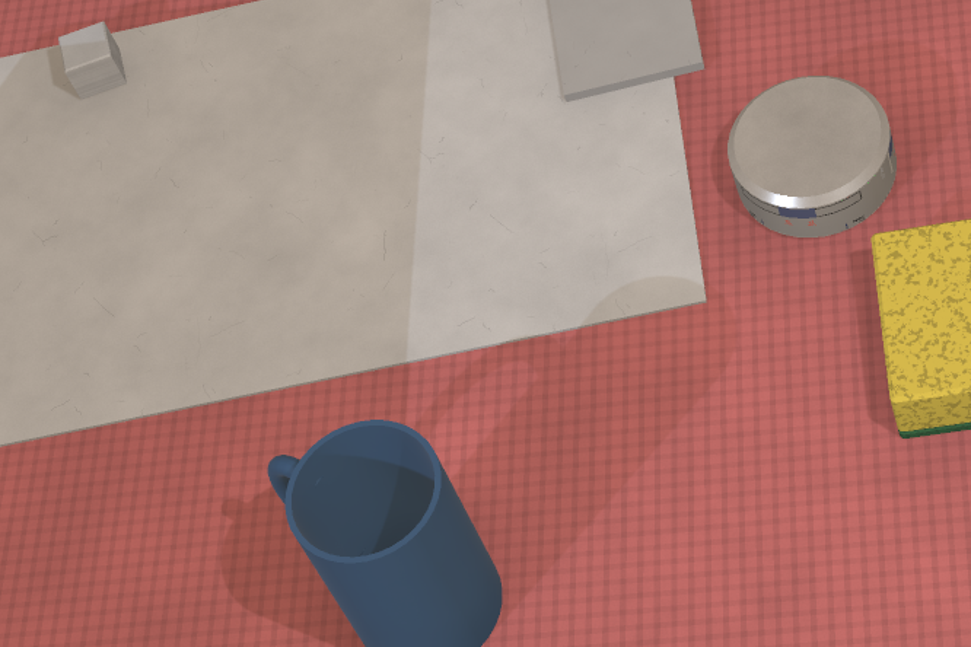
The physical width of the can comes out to 0.3 feet.
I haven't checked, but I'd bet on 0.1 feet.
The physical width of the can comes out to 0.3 feet.
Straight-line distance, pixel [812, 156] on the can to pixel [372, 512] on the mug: 1 foot.
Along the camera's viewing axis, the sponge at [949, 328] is 4.3 feet out.
